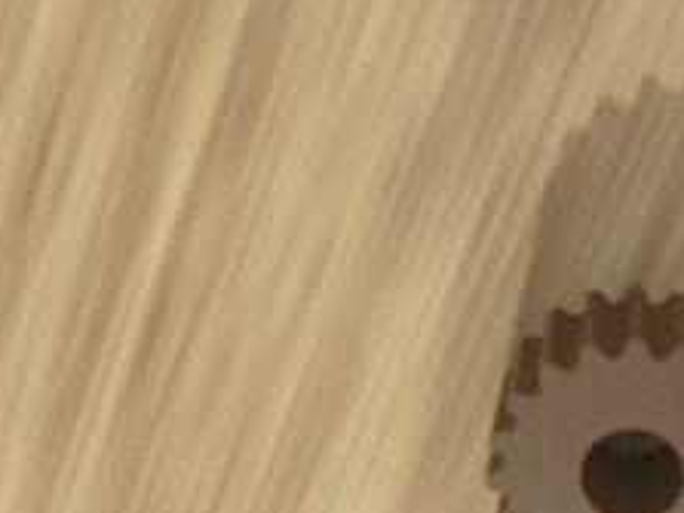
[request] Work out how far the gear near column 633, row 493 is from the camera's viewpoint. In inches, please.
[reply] 6.7 in
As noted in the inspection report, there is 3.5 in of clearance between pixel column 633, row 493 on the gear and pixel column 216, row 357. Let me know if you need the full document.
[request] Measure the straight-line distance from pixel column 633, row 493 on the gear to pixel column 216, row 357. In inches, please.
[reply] 3.5 in
